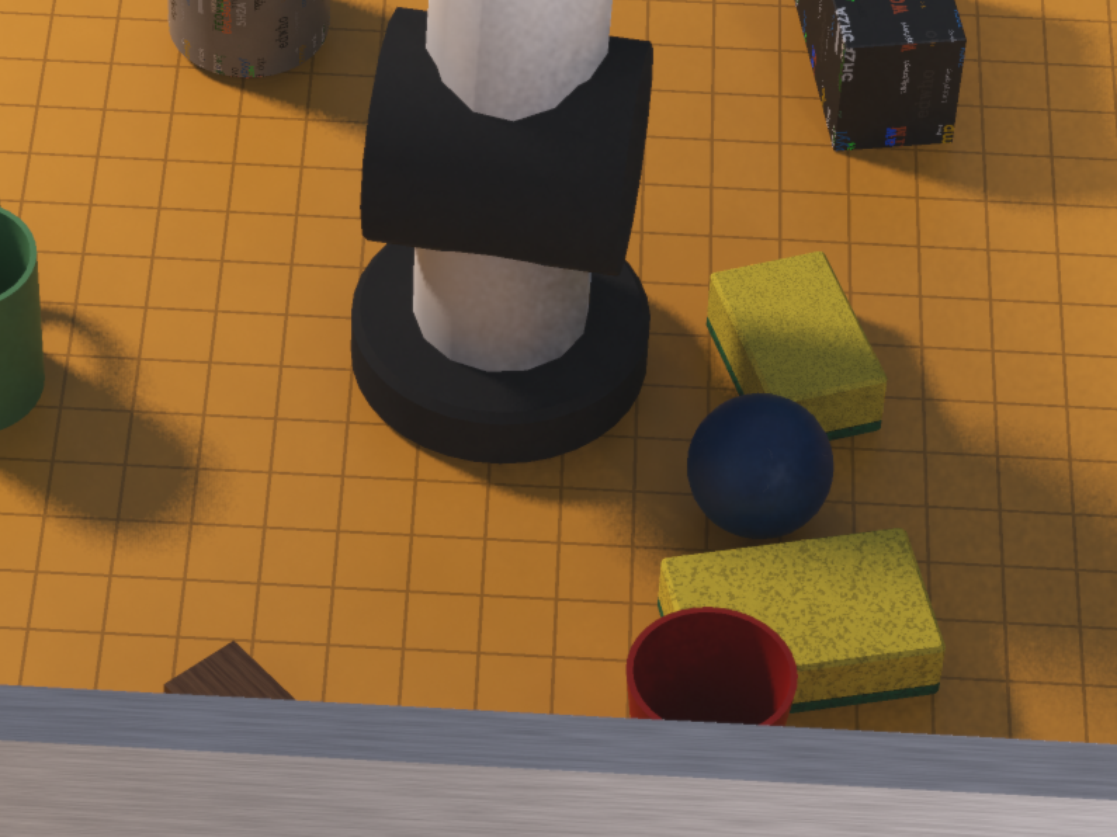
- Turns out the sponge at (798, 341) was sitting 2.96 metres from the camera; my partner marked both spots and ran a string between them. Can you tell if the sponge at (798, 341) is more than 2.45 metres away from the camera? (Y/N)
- Y
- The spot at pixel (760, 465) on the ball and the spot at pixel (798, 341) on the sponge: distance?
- It comes to 0.14 metres.
